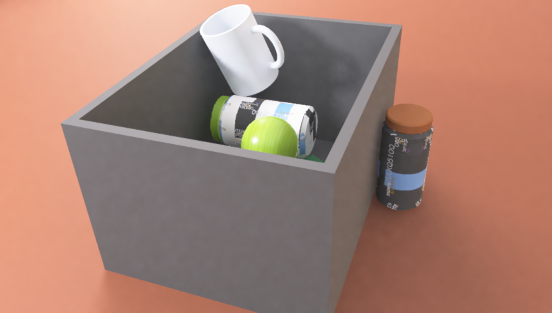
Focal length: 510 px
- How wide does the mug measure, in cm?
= 9.9
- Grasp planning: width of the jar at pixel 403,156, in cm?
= 6.5
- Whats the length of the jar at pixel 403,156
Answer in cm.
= 15.4
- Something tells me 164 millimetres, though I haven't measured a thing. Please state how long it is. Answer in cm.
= 15.4
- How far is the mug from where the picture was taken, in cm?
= 74.1
